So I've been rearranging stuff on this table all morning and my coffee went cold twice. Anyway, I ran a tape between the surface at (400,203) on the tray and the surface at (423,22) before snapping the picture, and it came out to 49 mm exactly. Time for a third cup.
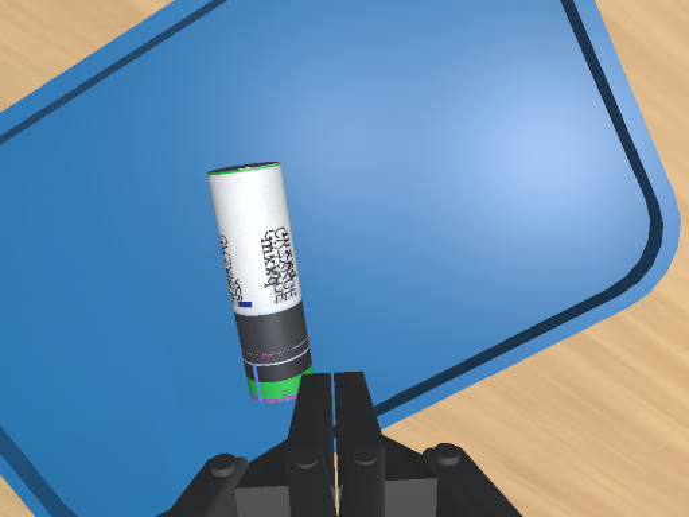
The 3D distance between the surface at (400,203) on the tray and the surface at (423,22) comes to 49 mm.
